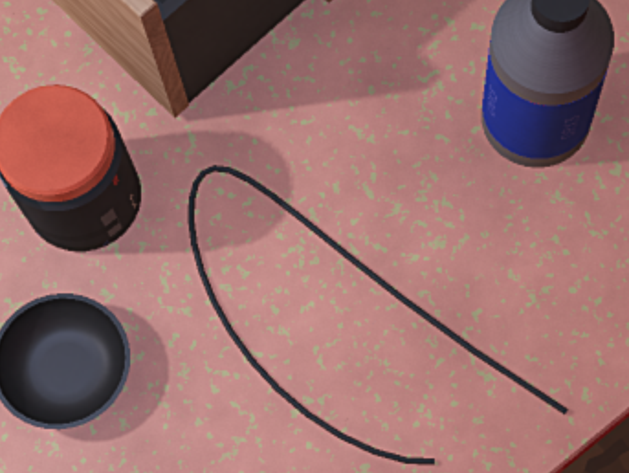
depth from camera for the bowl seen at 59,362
94 centimetres

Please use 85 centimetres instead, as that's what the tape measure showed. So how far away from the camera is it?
85 centimetres

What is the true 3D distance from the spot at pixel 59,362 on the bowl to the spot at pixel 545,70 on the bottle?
30 centimetres

